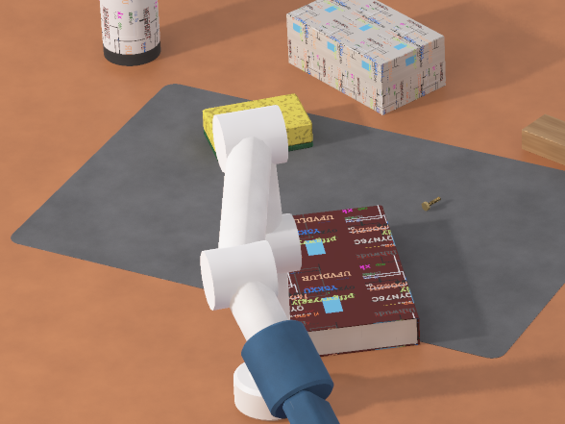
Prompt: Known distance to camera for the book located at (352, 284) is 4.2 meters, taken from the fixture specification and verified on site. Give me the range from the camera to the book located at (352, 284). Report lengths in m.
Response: The depth is 4.2 meters.

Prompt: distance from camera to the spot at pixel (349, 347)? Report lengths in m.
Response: Depth: 4.2 meters.

